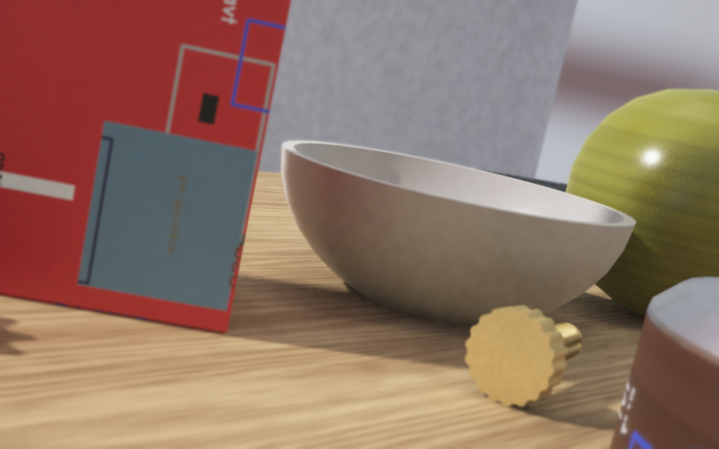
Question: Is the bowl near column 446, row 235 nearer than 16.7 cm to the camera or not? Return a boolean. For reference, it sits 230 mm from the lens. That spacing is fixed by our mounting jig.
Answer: false

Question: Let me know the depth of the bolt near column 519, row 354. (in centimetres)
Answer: 19.9 cm

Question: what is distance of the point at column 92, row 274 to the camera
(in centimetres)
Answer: 20.4 cm

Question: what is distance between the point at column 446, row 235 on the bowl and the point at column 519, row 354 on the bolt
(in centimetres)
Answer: 4.1 cm

